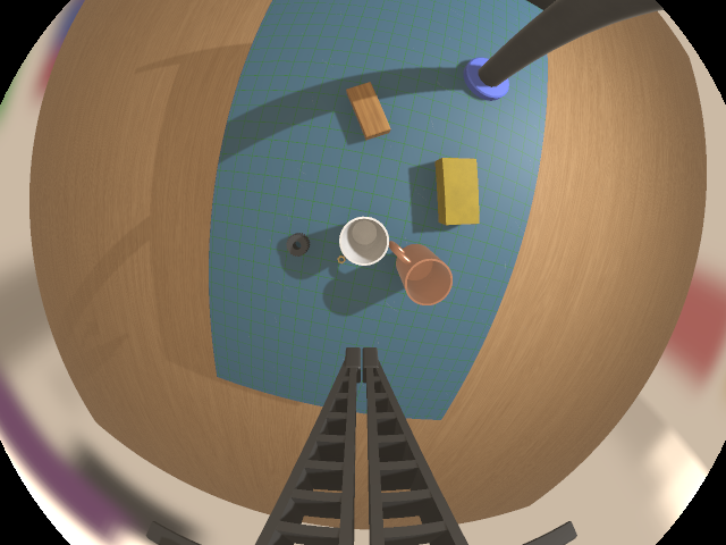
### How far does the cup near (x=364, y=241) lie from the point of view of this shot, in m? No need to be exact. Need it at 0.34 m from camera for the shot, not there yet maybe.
0.42 m

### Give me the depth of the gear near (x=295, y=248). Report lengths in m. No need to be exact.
0.42 m

